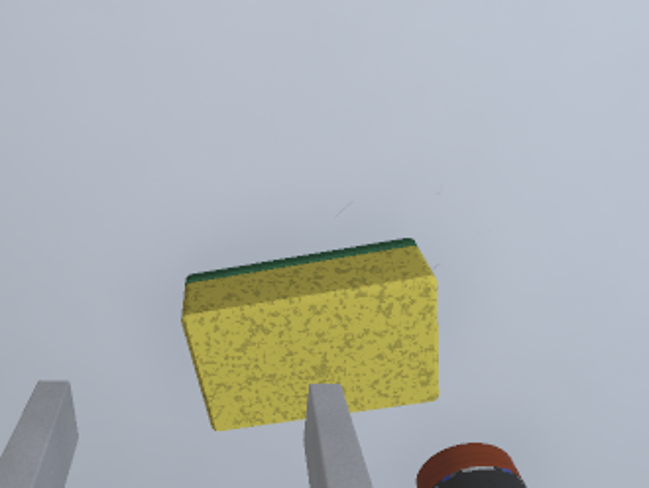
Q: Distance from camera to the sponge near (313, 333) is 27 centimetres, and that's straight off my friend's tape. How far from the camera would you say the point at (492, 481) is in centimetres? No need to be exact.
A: 35
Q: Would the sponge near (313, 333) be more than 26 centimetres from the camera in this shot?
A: Yes.
